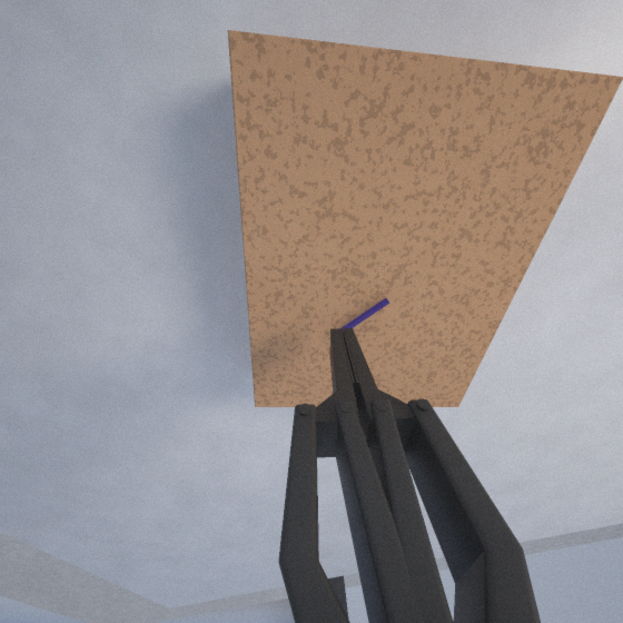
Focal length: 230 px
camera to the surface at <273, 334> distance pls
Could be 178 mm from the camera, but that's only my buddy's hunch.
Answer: 160 mm
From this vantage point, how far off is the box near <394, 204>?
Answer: 126 mm
